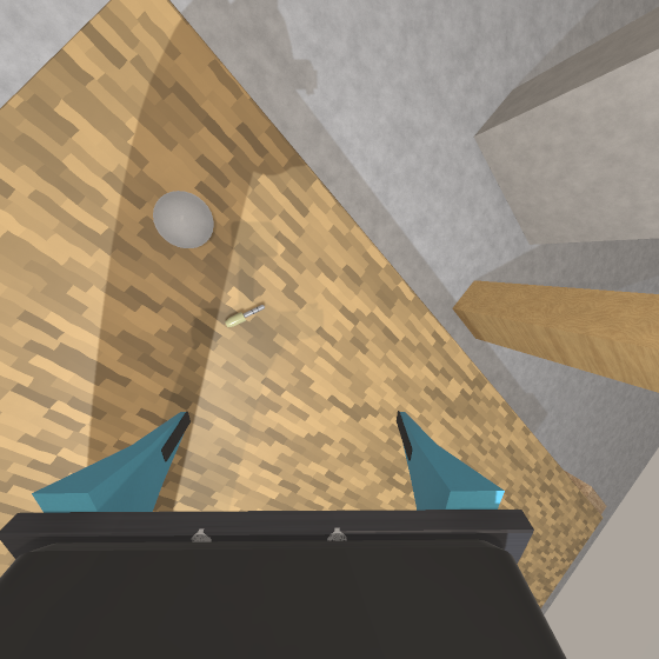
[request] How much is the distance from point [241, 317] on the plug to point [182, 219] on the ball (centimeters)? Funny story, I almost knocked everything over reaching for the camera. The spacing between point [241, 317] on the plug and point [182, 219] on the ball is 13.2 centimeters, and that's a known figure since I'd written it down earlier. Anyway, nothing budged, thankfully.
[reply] 13.2 cm
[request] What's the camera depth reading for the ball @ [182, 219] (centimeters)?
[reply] 28.4 cm
